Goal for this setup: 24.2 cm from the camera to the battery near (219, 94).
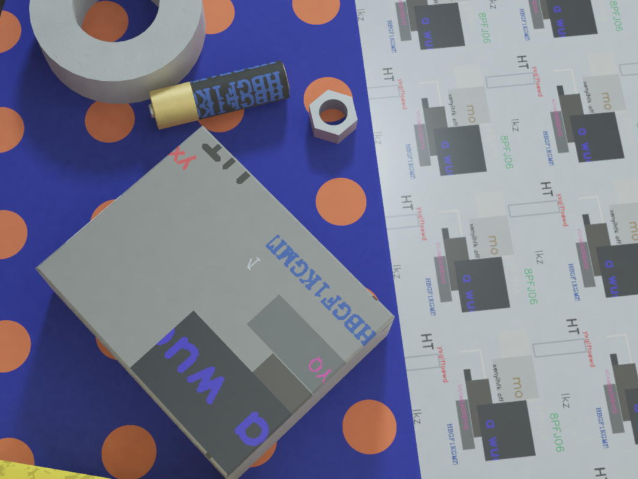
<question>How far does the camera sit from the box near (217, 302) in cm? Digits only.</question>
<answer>34.3</answer>
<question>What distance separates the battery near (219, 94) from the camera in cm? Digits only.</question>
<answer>38.2</answer>
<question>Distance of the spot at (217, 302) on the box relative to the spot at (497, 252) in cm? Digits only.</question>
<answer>85.9</answer>
